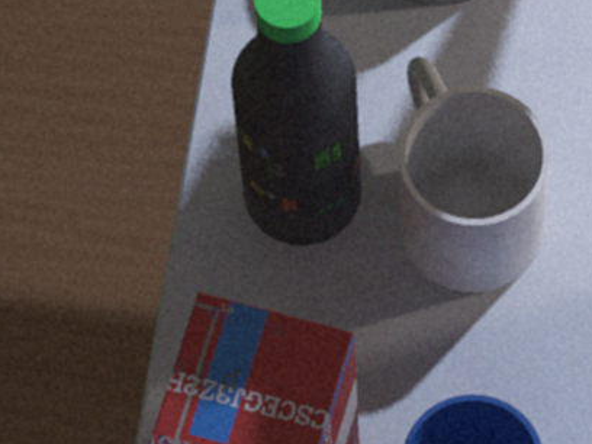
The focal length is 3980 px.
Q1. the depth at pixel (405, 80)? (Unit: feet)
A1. 7ft

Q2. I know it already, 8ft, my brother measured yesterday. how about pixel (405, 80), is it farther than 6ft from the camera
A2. yes

